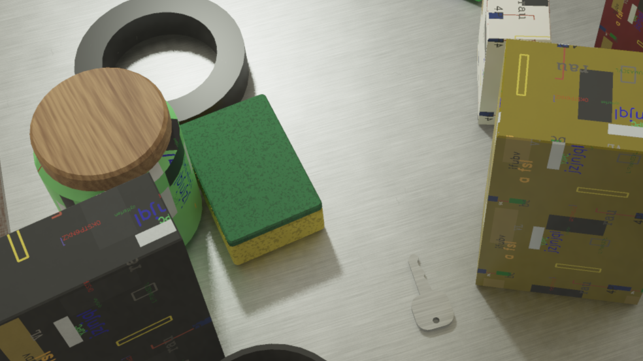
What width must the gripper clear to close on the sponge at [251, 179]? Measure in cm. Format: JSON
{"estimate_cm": 6.1}
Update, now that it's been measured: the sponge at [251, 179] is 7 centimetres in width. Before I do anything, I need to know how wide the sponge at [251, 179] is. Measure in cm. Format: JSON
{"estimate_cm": 7}
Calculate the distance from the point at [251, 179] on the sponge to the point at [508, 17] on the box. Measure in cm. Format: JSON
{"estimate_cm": 20.7}
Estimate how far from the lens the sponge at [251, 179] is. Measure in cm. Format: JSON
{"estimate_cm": 71.7}
